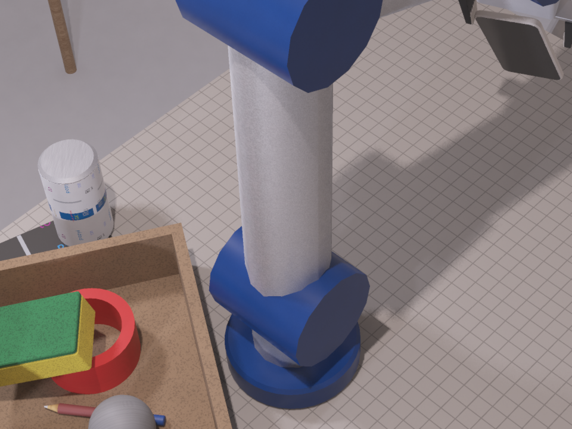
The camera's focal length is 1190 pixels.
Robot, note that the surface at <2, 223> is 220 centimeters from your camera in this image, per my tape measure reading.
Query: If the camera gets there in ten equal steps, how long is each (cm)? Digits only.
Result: 22
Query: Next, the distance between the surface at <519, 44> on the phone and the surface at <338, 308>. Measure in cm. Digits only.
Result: 32.4
